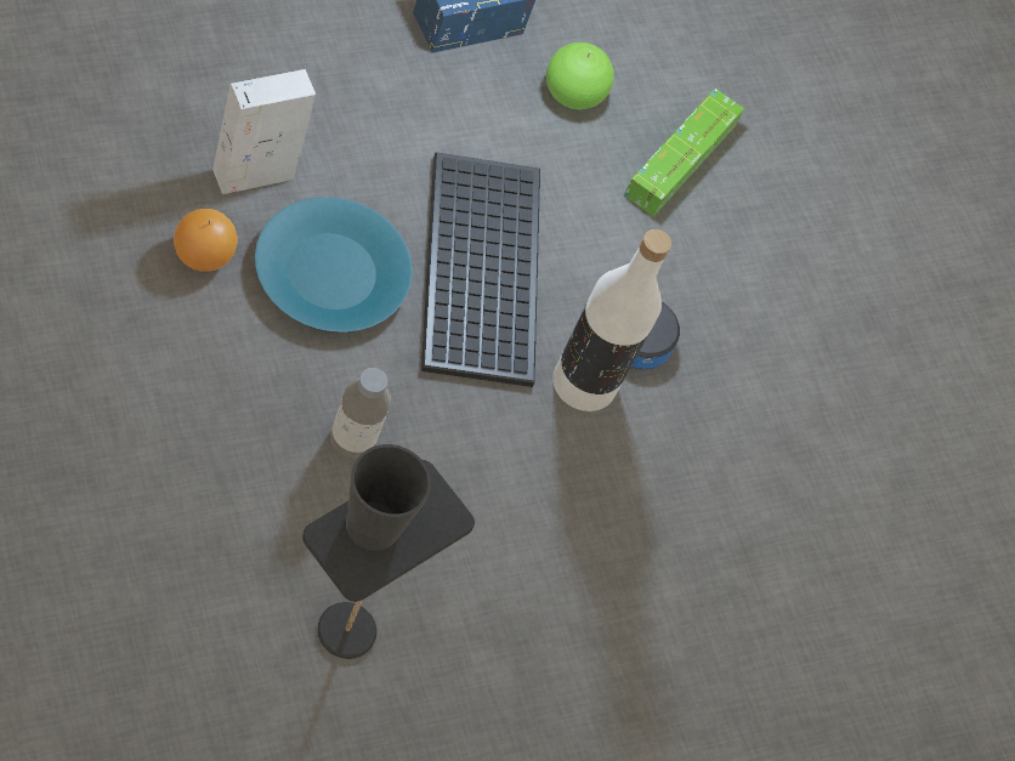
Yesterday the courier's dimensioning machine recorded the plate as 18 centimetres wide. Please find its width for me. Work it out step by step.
Actual size = 18.0 cm (from the question)
There's nothing to calculate: the width is 18.0 cm.
